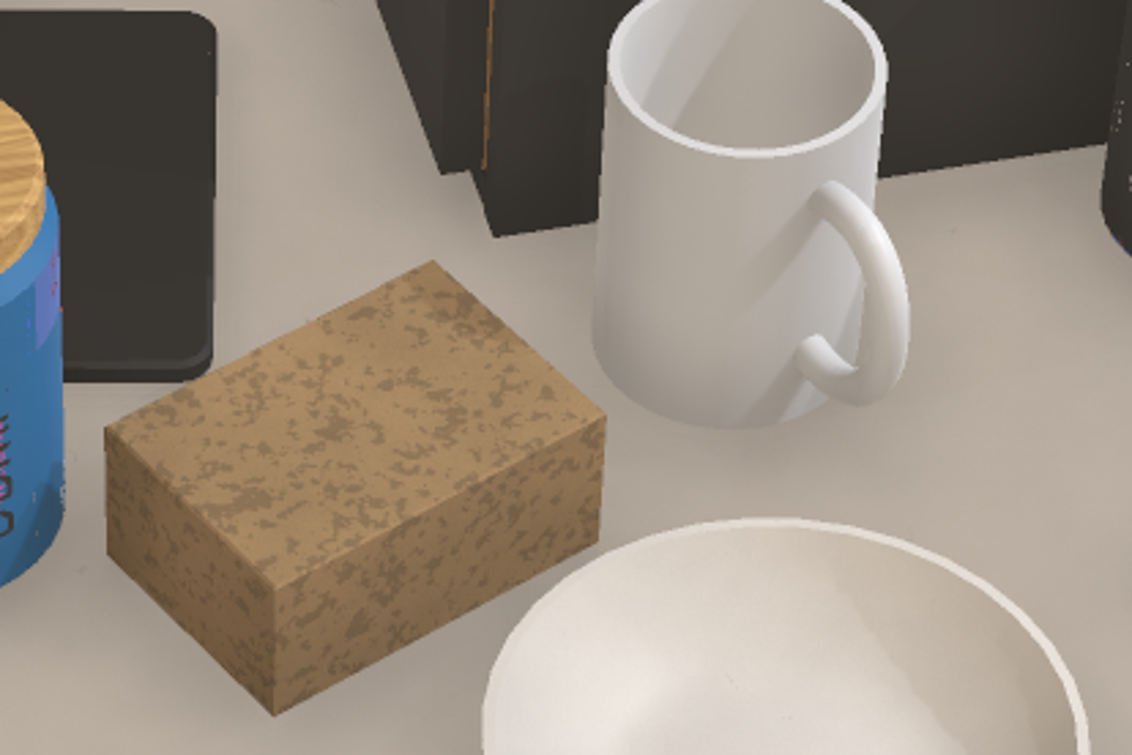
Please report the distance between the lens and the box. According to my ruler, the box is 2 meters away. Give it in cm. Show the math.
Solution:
Depth ~ 200.0 cm (as stated)
There's nothing to calculate: the depth is 200.0 cm.
